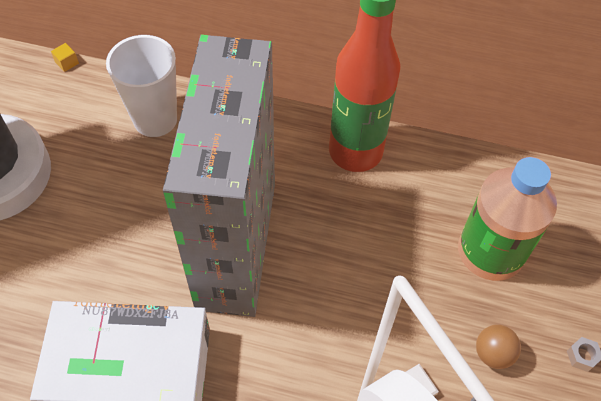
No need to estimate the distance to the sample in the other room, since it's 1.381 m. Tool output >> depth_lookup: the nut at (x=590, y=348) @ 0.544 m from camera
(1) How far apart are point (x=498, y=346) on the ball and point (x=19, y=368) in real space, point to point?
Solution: Approximately 0.346 m.
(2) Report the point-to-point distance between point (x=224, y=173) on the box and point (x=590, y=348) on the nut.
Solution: Approximately 0.314 m.
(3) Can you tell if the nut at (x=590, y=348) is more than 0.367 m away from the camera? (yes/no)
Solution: Yes.
